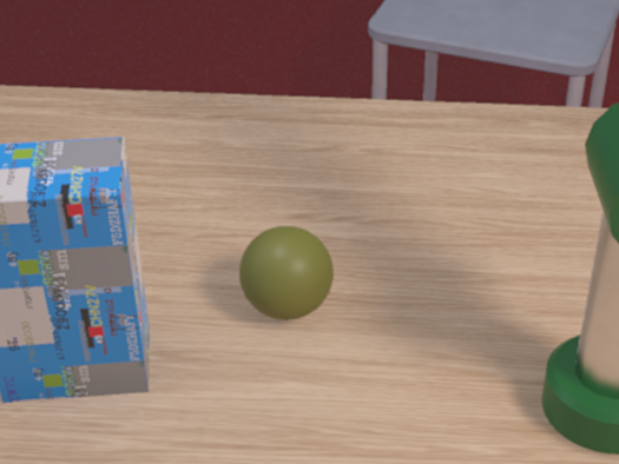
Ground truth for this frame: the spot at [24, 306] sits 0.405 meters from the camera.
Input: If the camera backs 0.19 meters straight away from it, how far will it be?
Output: 0.595 meters
